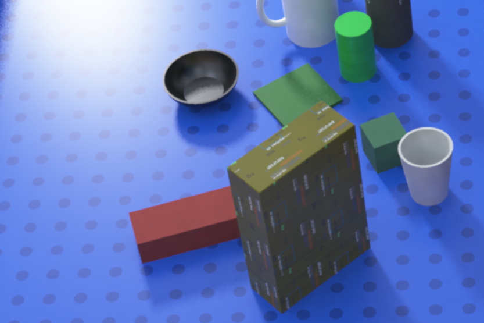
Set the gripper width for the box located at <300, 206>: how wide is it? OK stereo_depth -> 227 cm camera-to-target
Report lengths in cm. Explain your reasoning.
Distance = 227.0 cm (as stated)
Edge pixels: (237, 220), (363, 194)
Size in the image = sqrt((363 - 237)^2 + (220 - 194)^2) = 129 px
Focal length: about 1900 px
True size = distance * size in the image / focal length = 227.0 * 129 / 1900 = 15.4 cm
